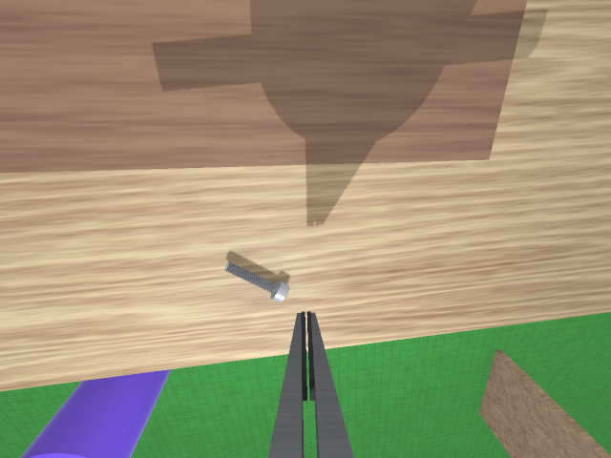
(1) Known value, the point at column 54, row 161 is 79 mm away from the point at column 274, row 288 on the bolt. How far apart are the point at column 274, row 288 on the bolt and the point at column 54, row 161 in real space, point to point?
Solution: 79 mm.
